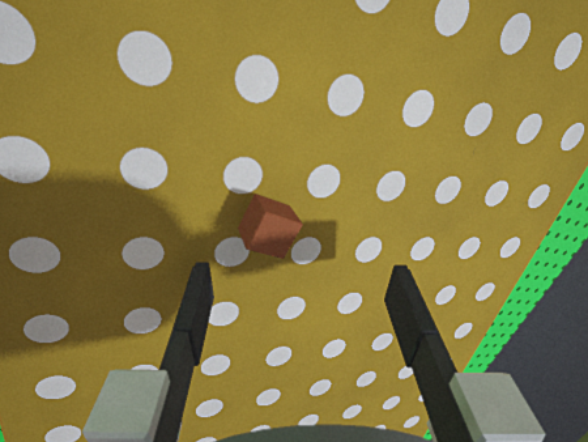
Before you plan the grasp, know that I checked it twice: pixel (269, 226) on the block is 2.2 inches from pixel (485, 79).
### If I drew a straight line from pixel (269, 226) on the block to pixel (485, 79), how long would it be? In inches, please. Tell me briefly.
Straight line: 2.2 inches.

